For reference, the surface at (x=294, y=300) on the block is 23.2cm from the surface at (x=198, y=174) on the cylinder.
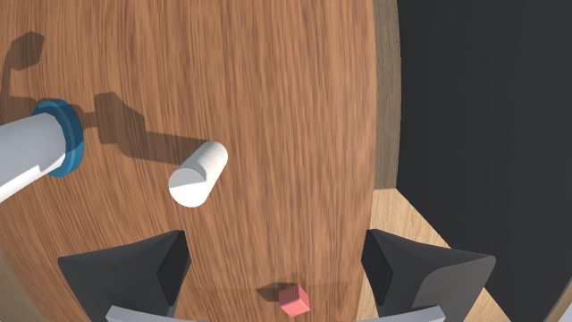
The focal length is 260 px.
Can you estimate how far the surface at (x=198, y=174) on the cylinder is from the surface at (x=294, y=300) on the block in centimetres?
23.2

